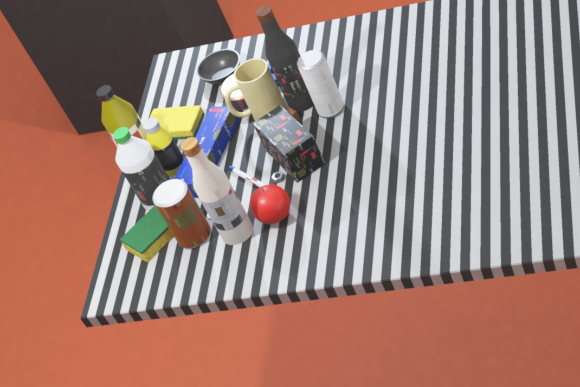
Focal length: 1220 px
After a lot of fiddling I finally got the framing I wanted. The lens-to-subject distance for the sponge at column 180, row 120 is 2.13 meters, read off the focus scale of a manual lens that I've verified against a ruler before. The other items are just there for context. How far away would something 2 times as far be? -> 4.26 meters
